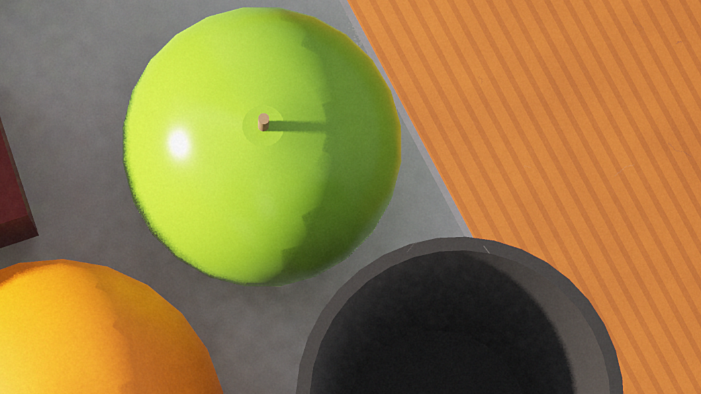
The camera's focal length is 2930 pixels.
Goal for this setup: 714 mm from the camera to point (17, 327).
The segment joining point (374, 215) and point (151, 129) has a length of 55 mm.
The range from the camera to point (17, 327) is 643 mm.
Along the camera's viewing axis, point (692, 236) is 1583 mm out.
